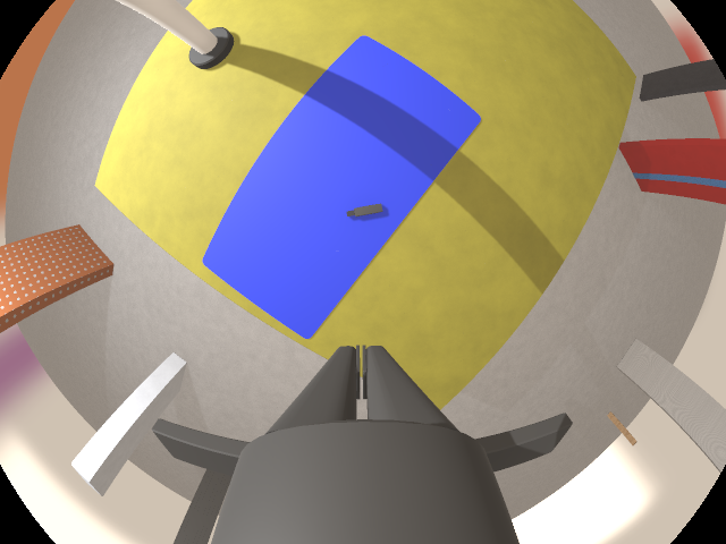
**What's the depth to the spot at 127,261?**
Roughly 101.6 cm.

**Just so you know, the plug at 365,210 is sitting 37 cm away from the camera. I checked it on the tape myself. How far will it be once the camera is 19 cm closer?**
18 cm.

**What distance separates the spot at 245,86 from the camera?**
Roughly 31.9 cm.

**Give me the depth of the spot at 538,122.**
Roughly 33.1 cm.

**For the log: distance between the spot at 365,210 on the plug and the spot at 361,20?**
Roughly 34.7 cm.

